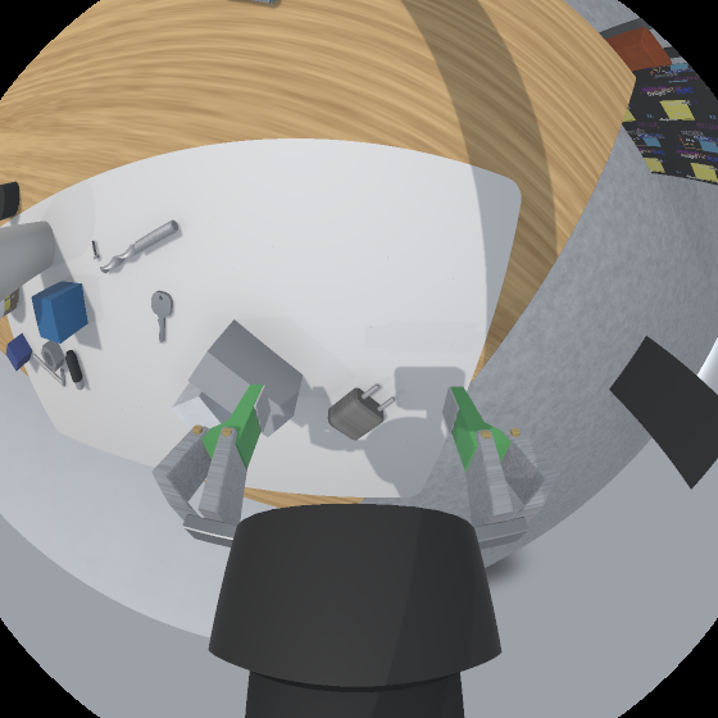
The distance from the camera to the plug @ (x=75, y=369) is 7.5 inches.
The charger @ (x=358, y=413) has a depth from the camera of 8.4 inches.
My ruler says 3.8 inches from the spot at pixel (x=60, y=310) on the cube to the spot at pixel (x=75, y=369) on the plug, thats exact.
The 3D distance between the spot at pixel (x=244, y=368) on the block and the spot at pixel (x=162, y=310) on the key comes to 3.7 inches.
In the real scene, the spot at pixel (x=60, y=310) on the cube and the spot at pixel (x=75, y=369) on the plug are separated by 3.8 inches, point to point.
